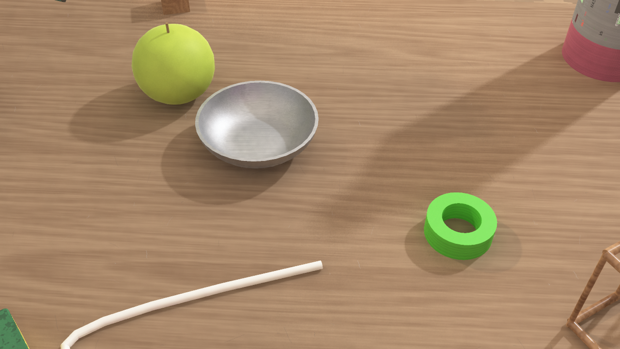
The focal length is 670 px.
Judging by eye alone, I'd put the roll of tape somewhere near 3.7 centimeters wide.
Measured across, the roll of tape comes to 5.4 centimeters.
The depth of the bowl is 64.3 centimeters.
